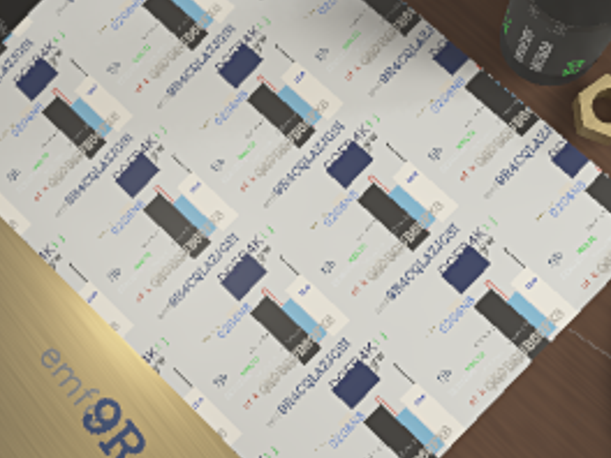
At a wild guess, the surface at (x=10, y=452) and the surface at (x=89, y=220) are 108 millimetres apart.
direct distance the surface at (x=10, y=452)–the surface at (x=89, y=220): 119 millimetres.
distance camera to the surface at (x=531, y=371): 386 millimetres.
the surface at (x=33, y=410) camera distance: 405 millimetres.
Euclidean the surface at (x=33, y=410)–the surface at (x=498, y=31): 287 millimetres.
